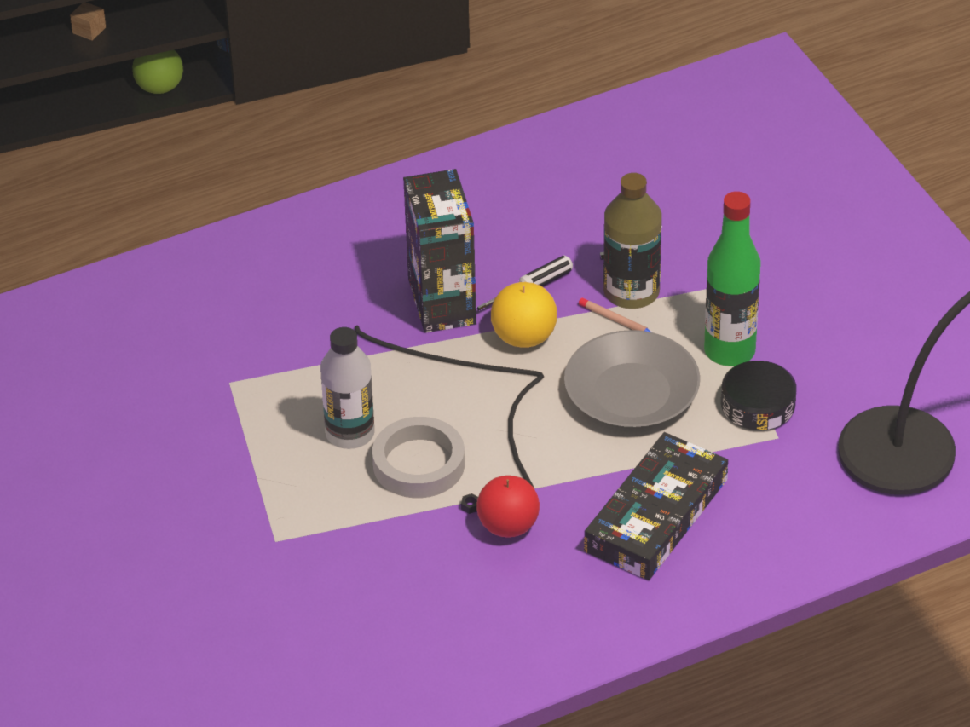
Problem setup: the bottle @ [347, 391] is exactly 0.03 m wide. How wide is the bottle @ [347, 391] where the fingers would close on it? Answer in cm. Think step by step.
Real span = 3.0 cm (from the question)
There's nothing to calculate: the width is 3.0 cm.
